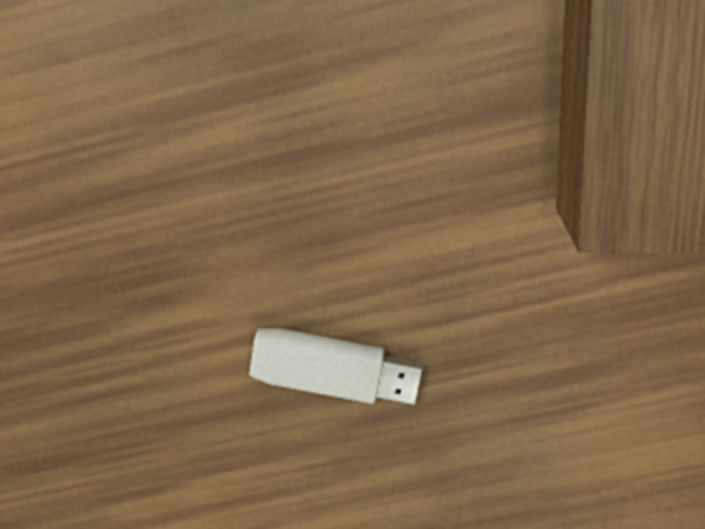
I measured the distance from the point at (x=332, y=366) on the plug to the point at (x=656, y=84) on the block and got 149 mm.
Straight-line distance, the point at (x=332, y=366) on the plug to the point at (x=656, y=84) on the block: 149 mm.
